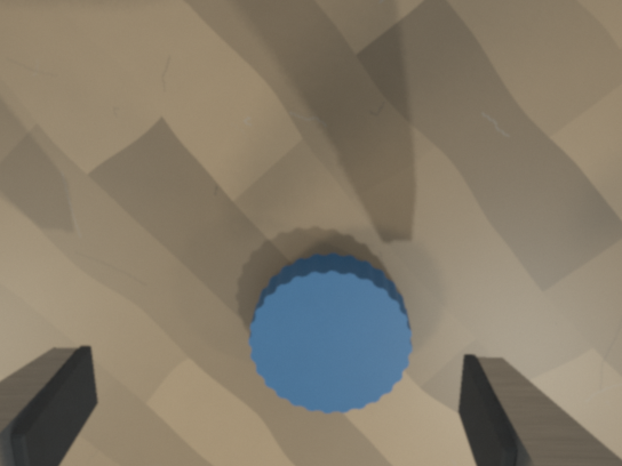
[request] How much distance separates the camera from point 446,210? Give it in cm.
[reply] 15.5
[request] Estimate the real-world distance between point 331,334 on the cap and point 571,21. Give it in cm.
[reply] 9.2
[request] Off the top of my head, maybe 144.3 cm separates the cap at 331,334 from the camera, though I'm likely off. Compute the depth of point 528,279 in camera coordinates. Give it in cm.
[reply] 16.1
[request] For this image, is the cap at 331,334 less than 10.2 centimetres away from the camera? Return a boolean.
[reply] False
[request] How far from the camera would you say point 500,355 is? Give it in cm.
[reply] 16.9
